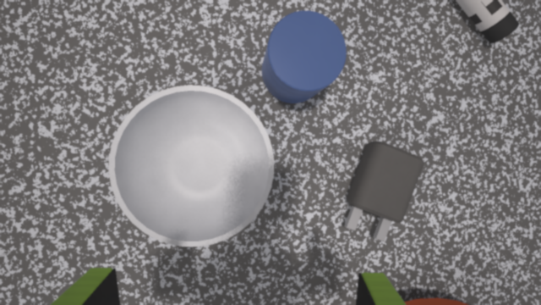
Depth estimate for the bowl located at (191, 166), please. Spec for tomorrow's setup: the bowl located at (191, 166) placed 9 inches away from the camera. About 7 inches from the camera.
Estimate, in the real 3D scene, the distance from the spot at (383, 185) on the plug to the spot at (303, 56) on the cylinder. approx 4 inches
